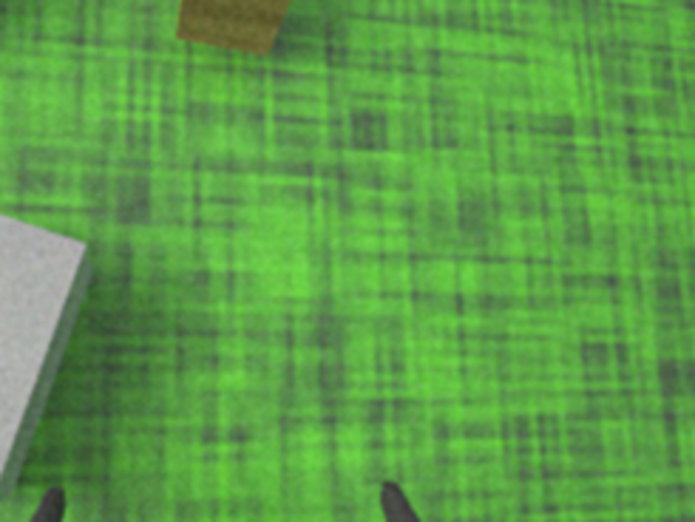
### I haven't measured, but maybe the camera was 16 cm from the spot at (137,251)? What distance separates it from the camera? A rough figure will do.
18 cm.

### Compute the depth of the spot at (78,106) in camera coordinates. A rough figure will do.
19 cm.

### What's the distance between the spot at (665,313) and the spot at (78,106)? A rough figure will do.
21 cm.

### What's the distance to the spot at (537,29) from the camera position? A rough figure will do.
25 cm.

